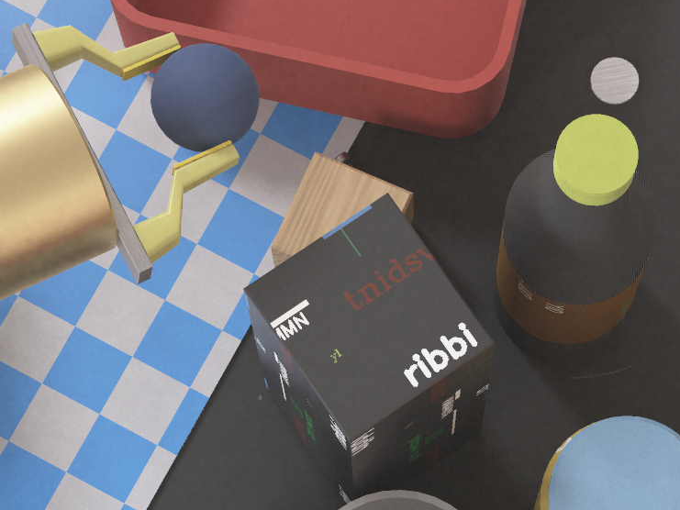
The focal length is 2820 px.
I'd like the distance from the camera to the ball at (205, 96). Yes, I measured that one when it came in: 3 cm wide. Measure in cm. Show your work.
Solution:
True size ≈ 3.0 cm (given)
Edges: (153, 110), (256, 82)
Size in the image = sqrt((256 - 153)^2 + (110 - 82)^2) = 107 px
Distance = focal length * true size / size in the image = 2820 * 3.0 / 107 = 79.1 cm
